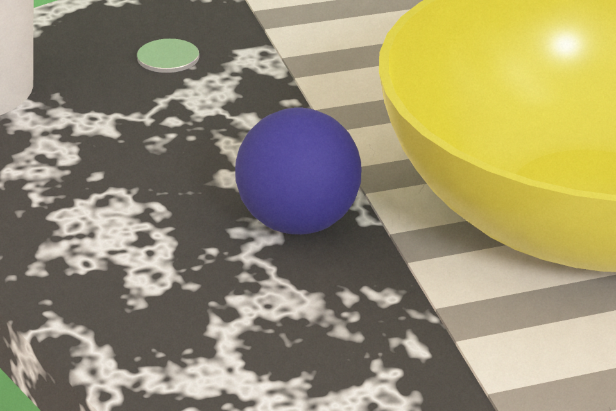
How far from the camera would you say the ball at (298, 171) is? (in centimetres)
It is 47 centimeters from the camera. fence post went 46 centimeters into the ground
47 centimeters

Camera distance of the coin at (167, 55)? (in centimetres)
59 centimeters

